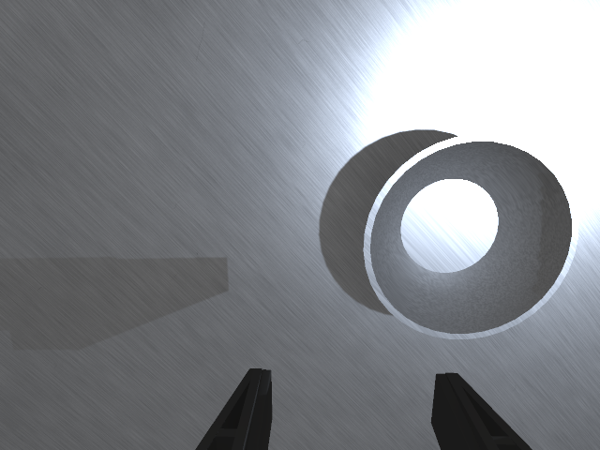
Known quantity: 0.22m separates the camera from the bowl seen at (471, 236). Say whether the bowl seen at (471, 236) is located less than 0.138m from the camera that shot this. No
